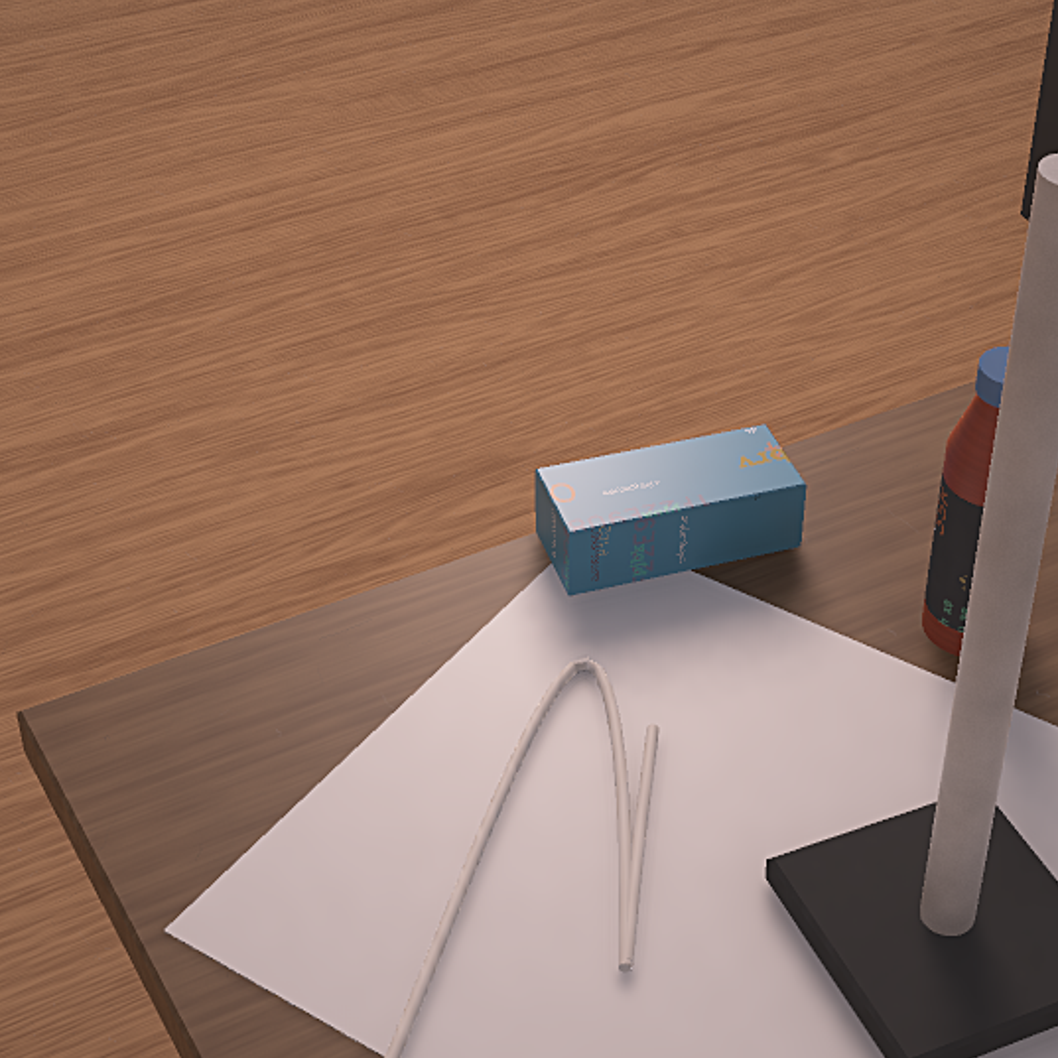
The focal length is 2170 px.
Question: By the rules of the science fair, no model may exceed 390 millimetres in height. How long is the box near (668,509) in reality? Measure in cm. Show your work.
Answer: Distance: about 104.9 cm
Endpoints: (539, 535), (802, 482)
Apparent size = sqrt((802 - 539)^2 + (535 - 482)^2) = 268 px
True size = distance * apparent size / focal length = 104.9 * 268 / 2170 = 13.0 cm
